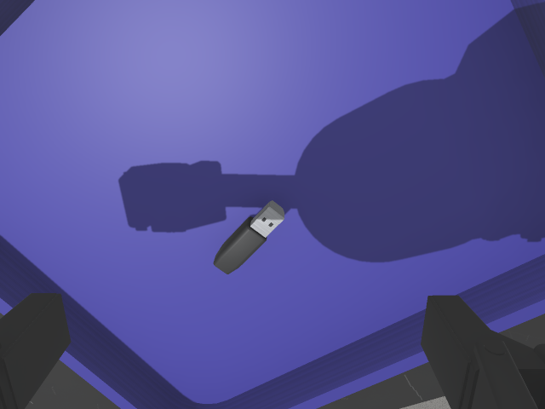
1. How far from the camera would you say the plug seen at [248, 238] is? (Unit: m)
0.168 m
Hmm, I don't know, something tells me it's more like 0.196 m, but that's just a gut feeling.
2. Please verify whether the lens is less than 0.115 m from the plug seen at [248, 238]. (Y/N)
N
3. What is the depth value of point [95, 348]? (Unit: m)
0.202 m
